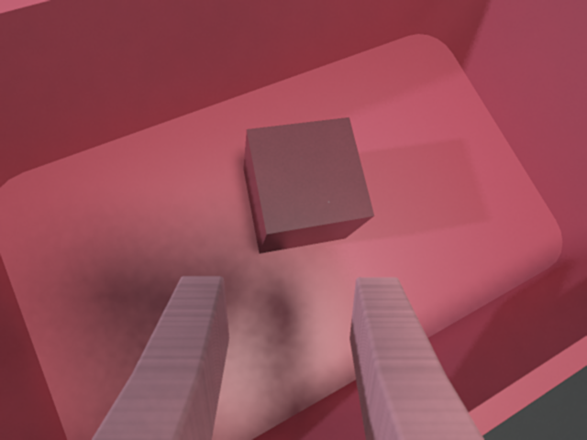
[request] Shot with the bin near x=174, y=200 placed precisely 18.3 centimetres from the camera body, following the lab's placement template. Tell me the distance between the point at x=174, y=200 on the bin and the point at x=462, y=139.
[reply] About 14.8 centimetres.
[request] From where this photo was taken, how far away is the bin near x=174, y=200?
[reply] 18.3 centimetres.
